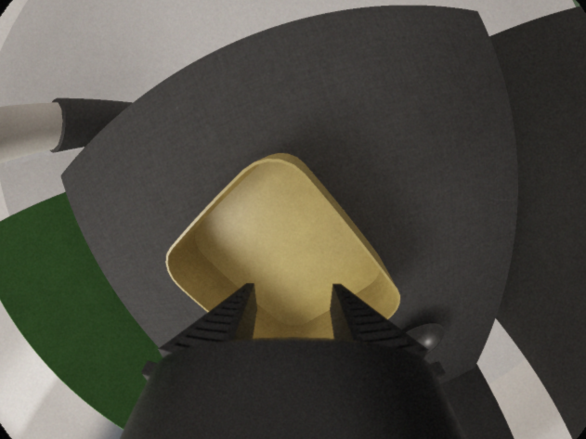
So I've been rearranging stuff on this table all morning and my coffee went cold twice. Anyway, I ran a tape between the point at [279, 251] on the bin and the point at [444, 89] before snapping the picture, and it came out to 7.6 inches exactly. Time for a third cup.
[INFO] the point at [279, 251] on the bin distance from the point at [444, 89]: 7.6 inches.
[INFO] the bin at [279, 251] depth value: 7.1 inches.
